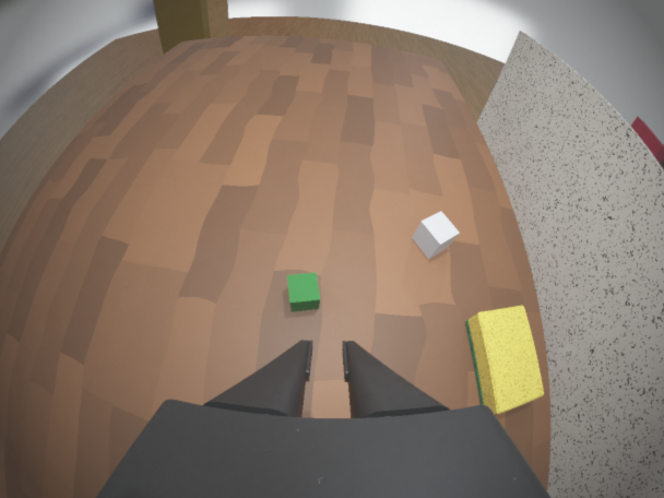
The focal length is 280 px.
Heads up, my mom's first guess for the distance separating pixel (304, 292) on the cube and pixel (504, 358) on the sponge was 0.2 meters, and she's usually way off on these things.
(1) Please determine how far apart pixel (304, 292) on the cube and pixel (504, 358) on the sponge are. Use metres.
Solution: ~0.203 meters
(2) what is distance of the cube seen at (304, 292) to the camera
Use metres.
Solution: ~0.244 meters
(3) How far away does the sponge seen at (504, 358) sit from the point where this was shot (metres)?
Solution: ~0.219 meters
